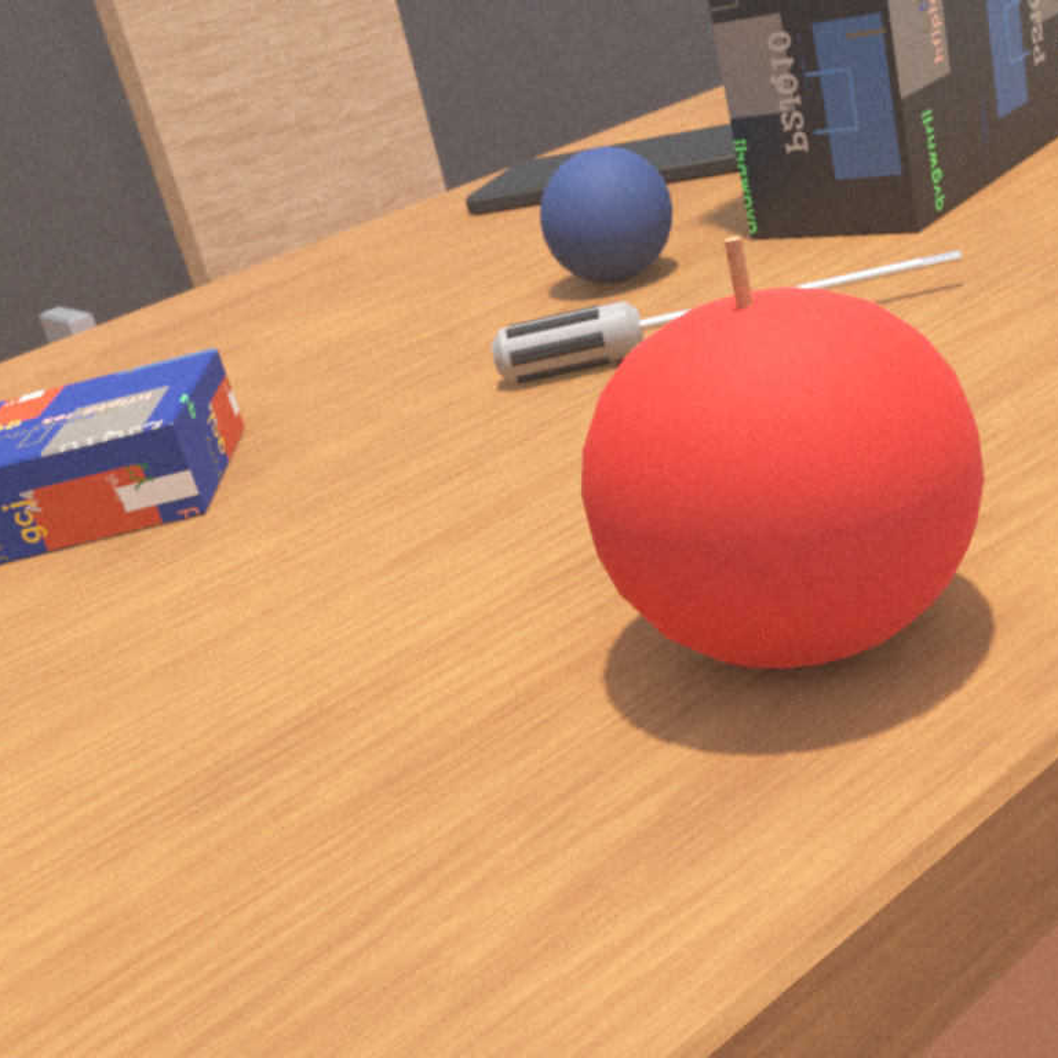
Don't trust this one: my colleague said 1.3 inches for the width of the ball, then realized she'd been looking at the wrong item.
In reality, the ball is 1.6 inches wide.
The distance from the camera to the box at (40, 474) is 13.4 inches.
